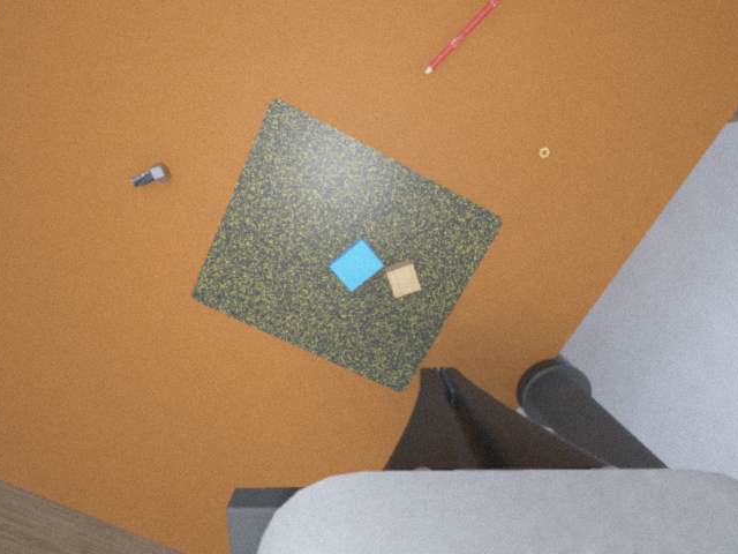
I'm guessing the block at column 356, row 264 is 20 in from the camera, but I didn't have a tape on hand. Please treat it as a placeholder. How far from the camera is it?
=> Around 16.9 in.
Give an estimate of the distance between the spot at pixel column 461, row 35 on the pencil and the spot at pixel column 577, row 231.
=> Roughly 10.1 in.
